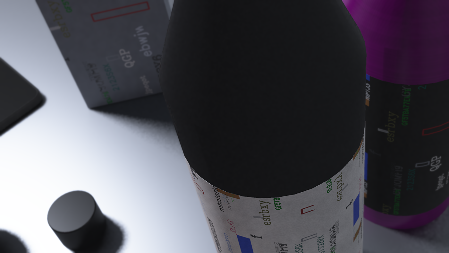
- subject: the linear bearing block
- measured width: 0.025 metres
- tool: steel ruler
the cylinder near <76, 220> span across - 0.033 metres
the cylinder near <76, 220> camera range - 0.385 metres
